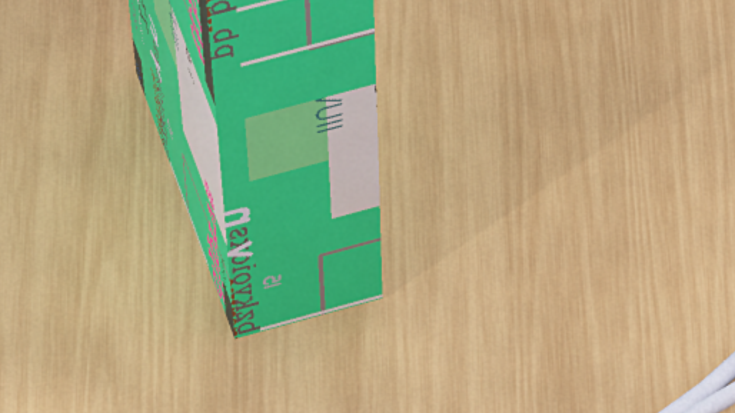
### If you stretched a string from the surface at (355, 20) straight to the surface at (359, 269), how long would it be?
~92 millimetres.

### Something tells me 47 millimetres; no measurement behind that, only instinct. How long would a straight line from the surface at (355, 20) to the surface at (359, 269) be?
~92 millimetres.

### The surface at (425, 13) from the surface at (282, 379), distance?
~115 millimetres.

